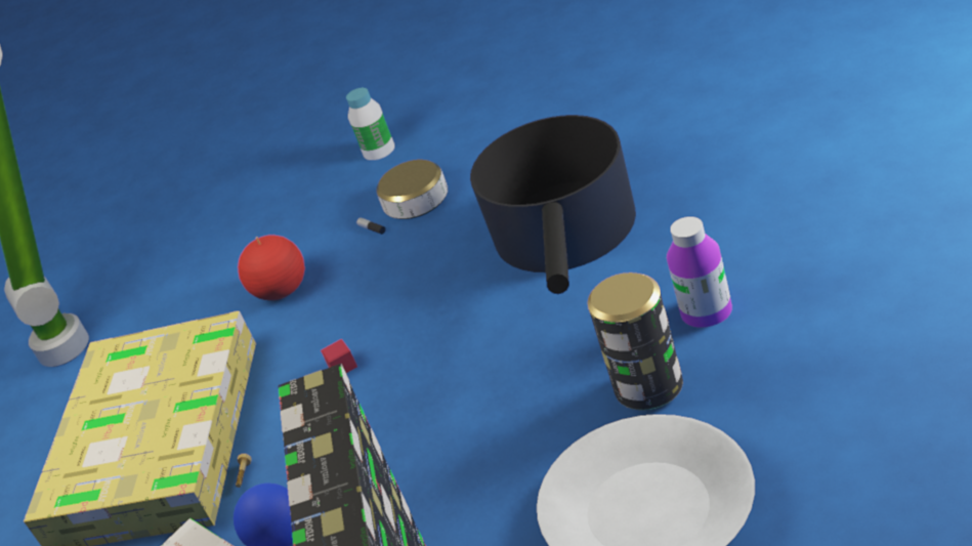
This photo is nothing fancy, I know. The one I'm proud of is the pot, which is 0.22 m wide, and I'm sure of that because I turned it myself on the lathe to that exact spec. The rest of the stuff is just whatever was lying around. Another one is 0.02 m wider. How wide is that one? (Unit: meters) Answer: That would be 0.24 m.
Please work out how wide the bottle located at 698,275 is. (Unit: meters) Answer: 0.07 m
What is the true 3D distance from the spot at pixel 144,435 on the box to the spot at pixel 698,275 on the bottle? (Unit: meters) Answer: 0.81 m
